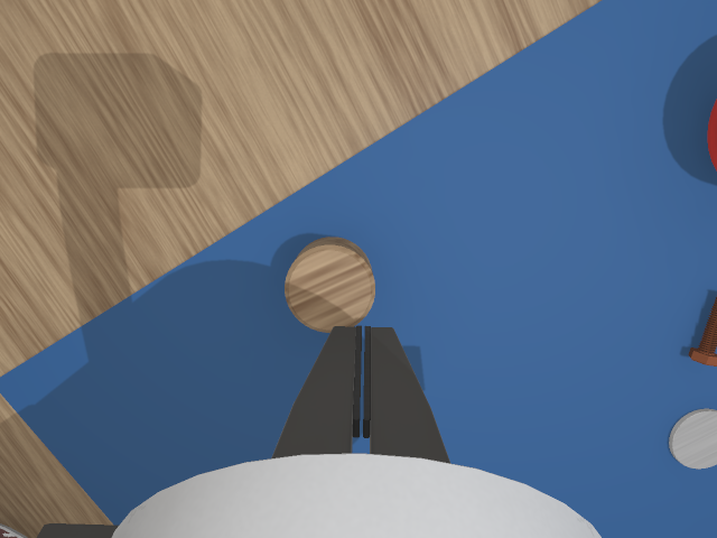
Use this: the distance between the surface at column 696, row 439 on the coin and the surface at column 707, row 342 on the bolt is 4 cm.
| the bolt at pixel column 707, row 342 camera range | 14.9 cm |
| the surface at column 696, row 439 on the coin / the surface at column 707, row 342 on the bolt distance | 4 cm |
